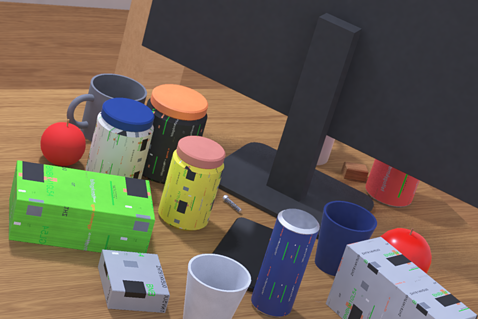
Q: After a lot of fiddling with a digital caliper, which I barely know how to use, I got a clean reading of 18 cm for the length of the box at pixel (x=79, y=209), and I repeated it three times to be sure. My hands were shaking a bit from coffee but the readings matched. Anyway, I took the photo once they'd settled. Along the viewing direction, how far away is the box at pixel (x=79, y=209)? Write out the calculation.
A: Actual size ≈ 18.0 cm (as stated)
Edge pixels: (9, 199), (154, 221)
Size in the image = √((154 - 9)² + (221 - 199)²) = 147 px
Focal length ≈ 1330 px
Distance = focal length · actual size / size in the image = 1330 · 18.0 / 147 = 162.9 cm
